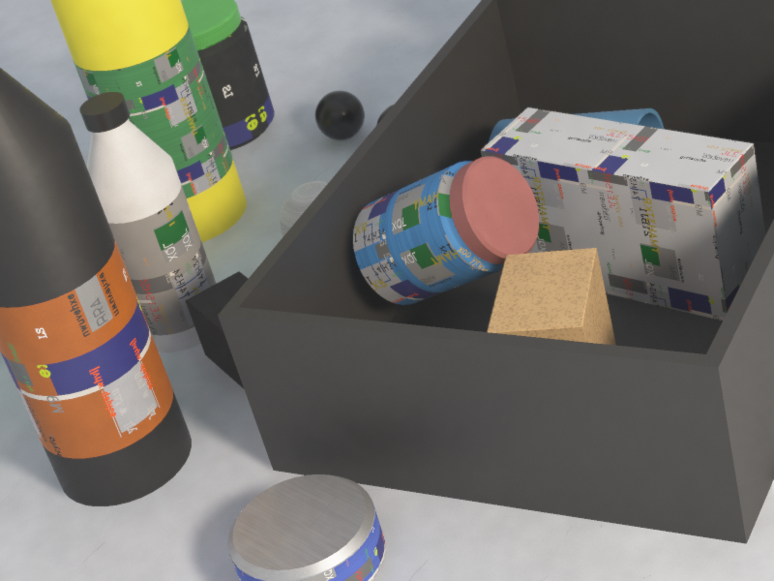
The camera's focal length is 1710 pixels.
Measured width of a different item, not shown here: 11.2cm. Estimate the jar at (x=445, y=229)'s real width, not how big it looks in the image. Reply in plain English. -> I'd estimate 6.9cm.
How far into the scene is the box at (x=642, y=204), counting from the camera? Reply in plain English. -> It's roughly 105.2cm from the lens.
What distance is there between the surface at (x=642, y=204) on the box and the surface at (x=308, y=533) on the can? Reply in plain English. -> I get 29.3cm.
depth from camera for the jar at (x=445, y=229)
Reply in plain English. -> Depth: 102.5cm.
